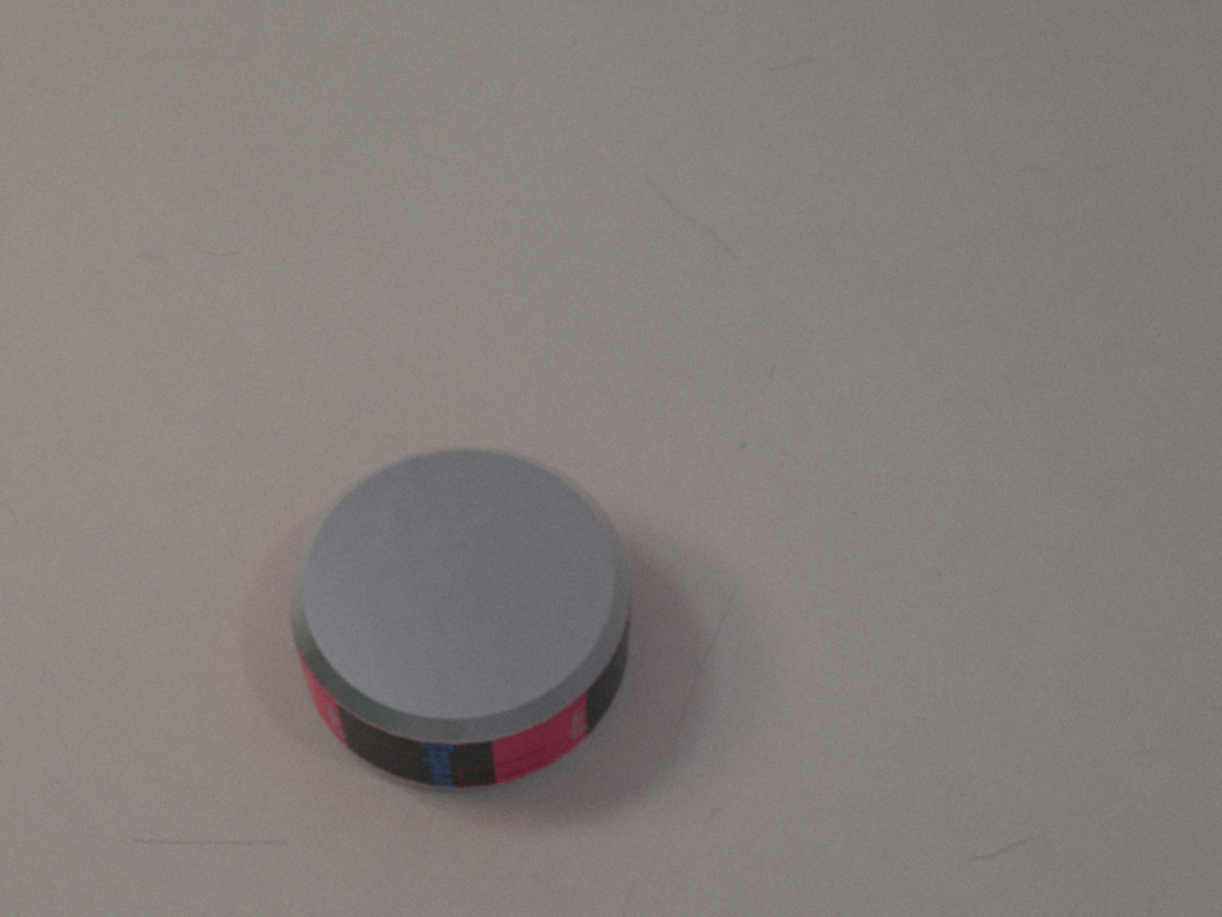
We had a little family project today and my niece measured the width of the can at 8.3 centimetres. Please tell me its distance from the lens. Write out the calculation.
True size = 8.3 cm (from the question)
Endpoints: (290, 617), (629, 617)
Size in pixels = 629 − 290 = 339 px
Focal length ≈ 1900 px
Distance = focal length × true size ÷ size in pixels = 1900 × 8.3 ÷ 339 = 46.5 cm
